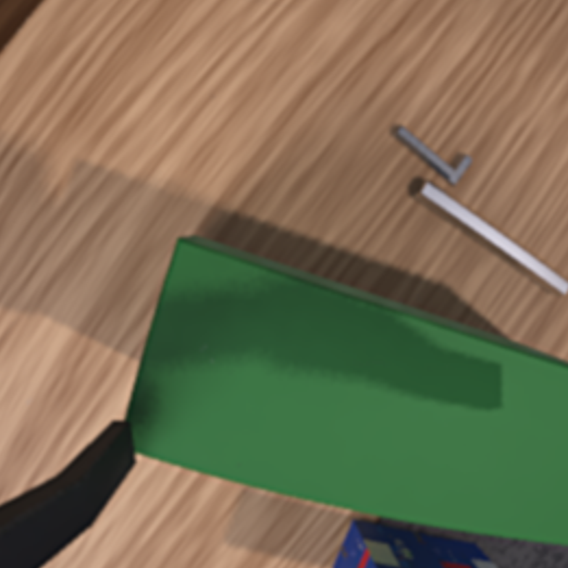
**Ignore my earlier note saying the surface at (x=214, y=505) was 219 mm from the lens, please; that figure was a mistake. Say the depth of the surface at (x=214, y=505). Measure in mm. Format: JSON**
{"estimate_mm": 234}

